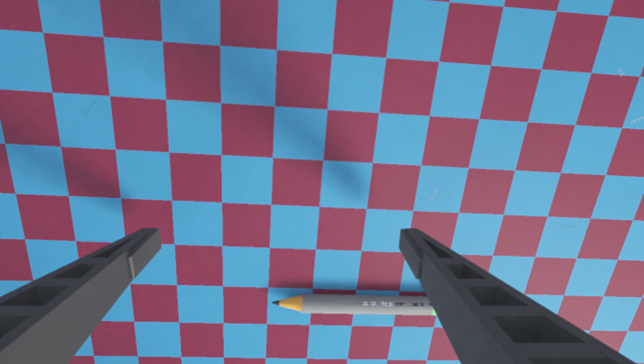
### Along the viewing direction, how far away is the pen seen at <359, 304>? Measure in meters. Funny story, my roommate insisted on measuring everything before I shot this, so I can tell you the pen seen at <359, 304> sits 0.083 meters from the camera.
0.083

